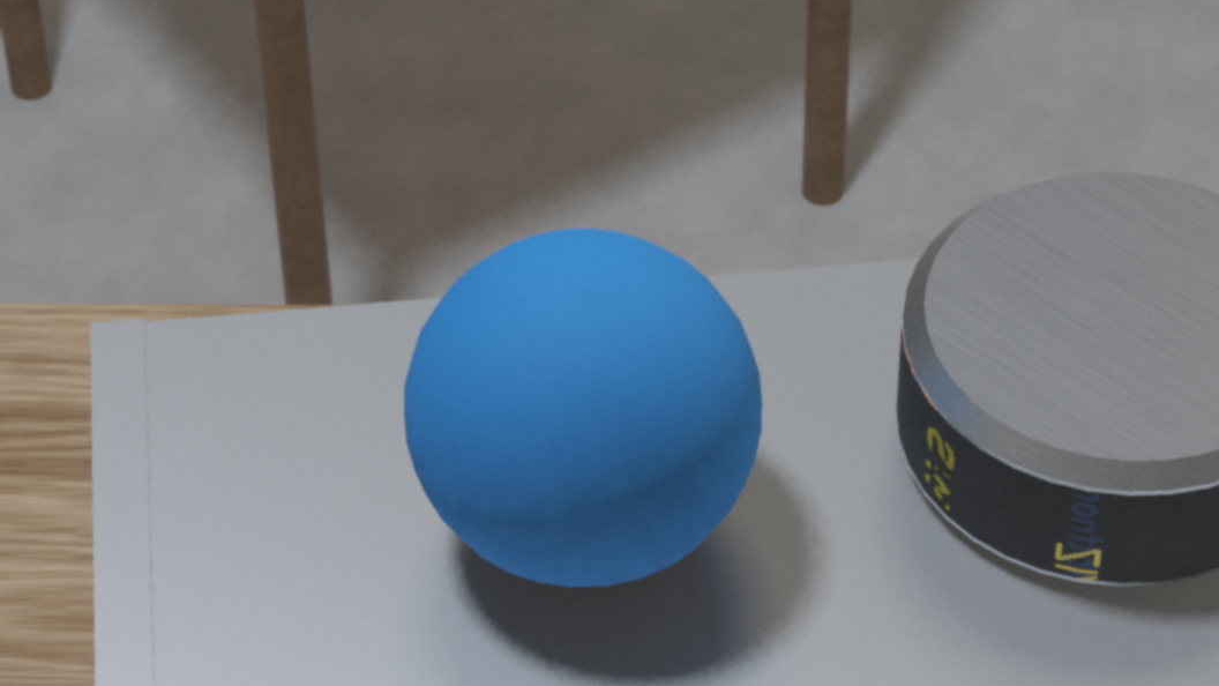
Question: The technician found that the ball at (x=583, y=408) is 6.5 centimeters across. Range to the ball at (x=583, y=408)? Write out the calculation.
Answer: Real size = 6.5 cm, as given
Edges: (404, 407), (761, 407)
Apparent size = 761 - 404 = 357 px
Focal length: about 3780 px
Distance = focal length * real size / apparent size = 3780 * 6.5 / 357 = 68.8 cm
